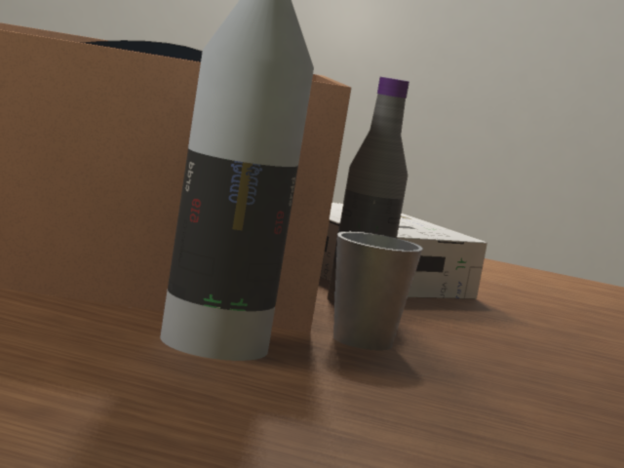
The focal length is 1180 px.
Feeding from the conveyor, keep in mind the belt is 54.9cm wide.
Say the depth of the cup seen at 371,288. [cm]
100.9
